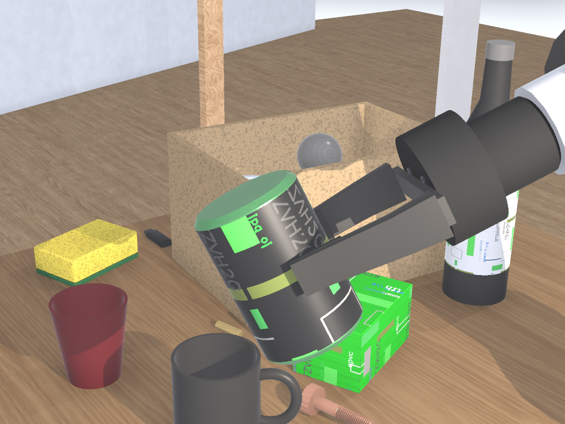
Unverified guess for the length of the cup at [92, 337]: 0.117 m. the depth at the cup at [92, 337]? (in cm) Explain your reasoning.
True span: about 10.4 cm
Edge pixels: (88, 283), (88, 388)
Apparent span = 388 - 283 = 105 px
Focal length: about 850 px
Depth = focal length * true span / apparent span = 850 * 10.4 / 105 = 84.2 cm
